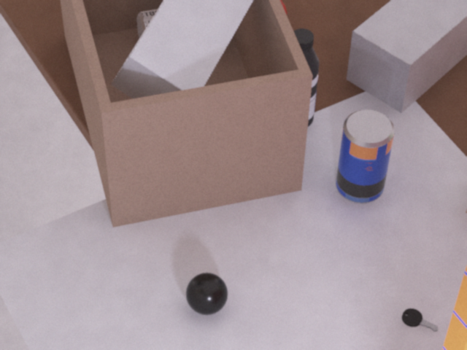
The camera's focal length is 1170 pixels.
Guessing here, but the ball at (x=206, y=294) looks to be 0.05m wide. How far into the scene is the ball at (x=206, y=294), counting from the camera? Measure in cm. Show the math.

Real size ≈ 5.1 cm
Opposite edges: (192, 308), (221, 279)
Size in pixels = √((221 − 192)² + (308 − 279)²) = 41 px
Depth = focal length × real size / size in pixels = 1170 × 5.1 / 41 = 145.5 cm
